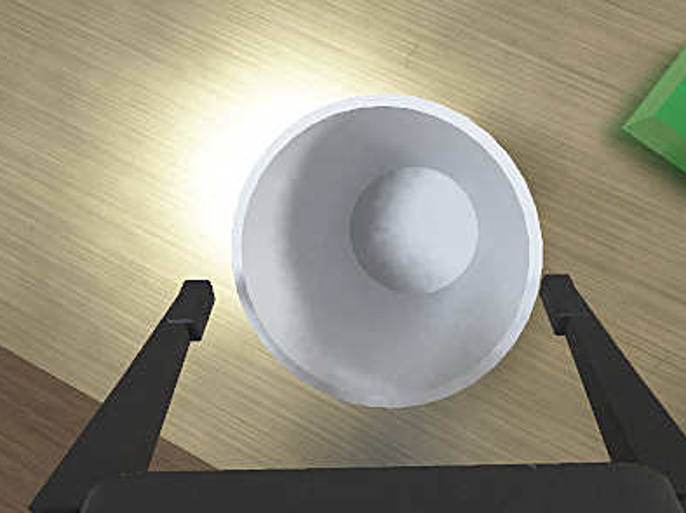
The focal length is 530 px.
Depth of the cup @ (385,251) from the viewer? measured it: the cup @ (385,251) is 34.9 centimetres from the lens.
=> 34.9 centimetres
